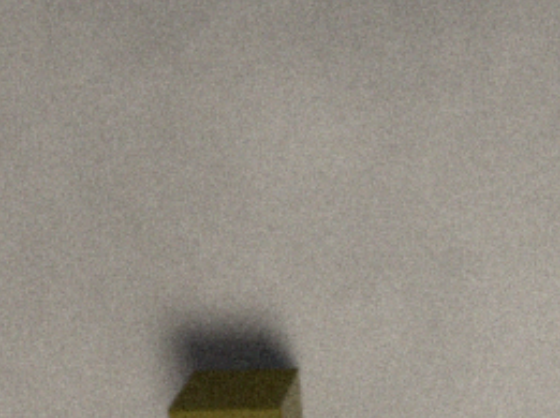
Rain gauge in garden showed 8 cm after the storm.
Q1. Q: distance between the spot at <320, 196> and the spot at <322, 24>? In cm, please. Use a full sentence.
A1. The straight-line distance between the spot at <320, 196> and the spot at <322, 24> is 4 cm.

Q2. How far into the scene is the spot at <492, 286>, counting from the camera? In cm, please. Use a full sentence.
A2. The spot at <492, 286> has a depth from the camera of 28 cm.

